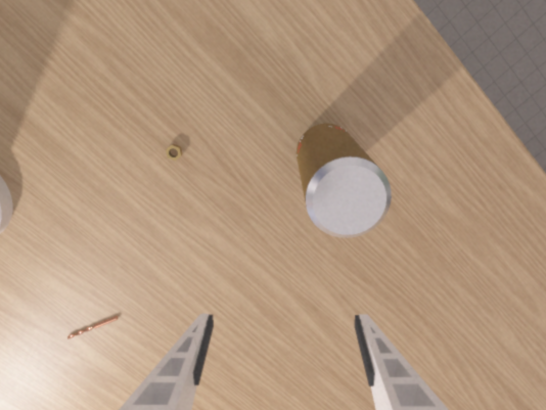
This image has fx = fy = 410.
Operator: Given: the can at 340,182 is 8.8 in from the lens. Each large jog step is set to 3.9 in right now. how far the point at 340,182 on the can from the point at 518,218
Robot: 9 in
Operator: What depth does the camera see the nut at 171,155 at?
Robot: 13.4 in from the camera.
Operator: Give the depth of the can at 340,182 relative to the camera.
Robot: Depth: 8.8 in.
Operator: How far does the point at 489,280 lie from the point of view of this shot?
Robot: That's 15.1 in.
